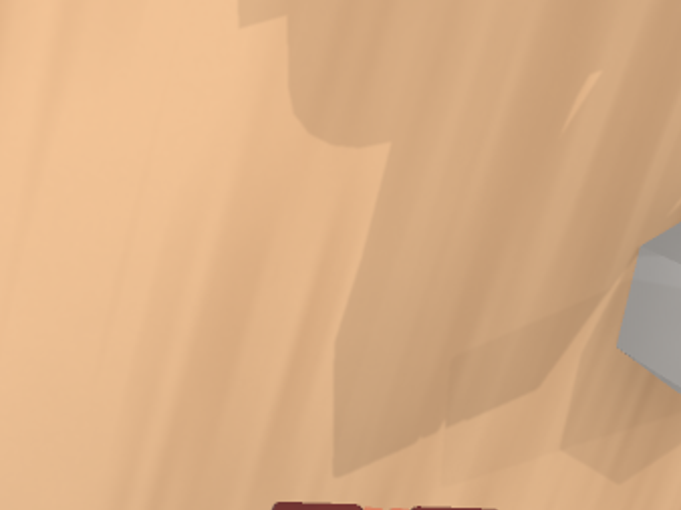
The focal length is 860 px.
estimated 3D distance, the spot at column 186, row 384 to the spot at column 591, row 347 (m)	0.06
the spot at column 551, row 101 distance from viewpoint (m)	0.1
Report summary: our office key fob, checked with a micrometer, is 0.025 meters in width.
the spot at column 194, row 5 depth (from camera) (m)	0.08
